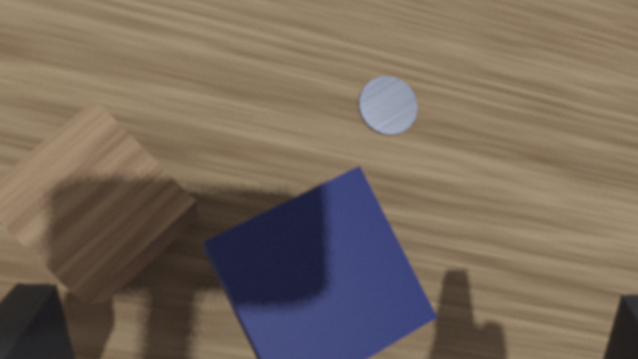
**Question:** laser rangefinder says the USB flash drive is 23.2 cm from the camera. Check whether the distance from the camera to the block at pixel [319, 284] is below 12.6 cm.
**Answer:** No

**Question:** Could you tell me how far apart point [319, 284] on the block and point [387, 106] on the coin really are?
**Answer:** 8.1 cm or so.

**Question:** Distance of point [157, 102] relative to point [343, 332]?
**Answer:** That's roughly 9.7 cm.

